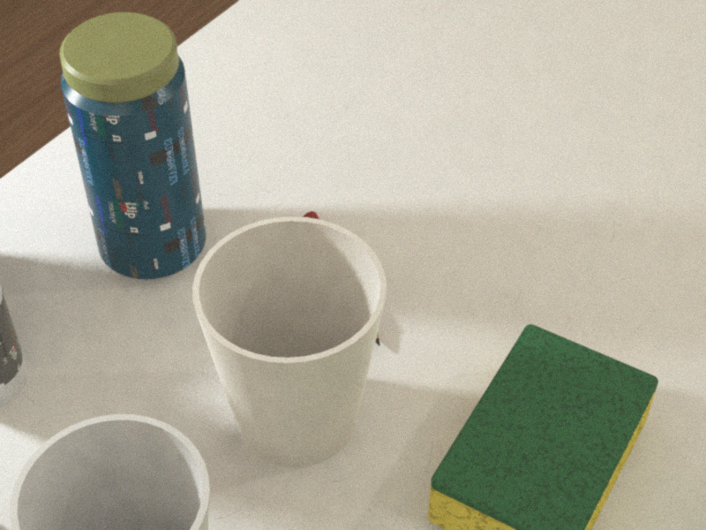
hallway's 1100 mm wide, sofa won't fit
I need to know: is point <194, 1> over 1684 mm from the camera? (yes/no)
yes
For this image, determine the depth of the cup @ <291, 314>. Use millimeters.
640
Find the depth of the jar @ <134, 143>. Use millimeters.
629
